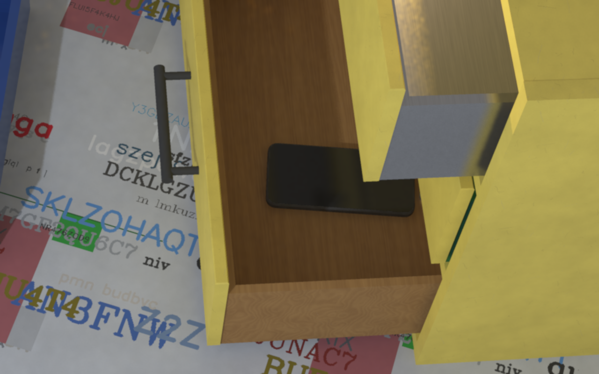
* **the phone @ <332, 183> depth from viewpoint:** 1.6 m
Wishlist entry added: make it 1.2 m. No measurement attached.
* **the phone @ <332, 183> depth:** 1.6 m
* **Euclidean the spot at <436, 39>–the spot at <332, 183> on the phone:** 0.3 m
